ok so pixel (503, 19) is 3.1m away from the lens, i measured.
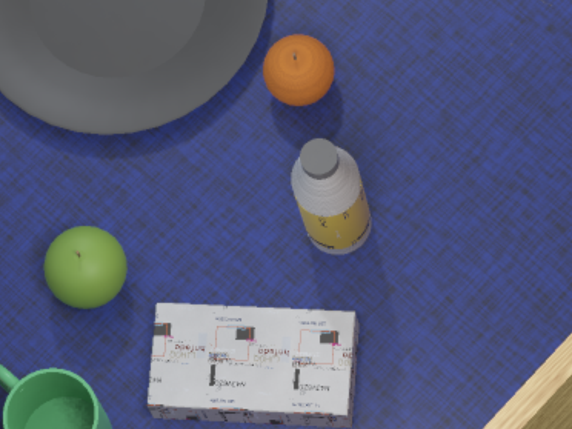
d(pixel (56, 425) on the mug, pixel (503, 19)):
0.5m
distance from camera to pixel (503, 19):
3.1m
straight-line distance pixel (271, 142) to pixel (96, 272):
0.2m
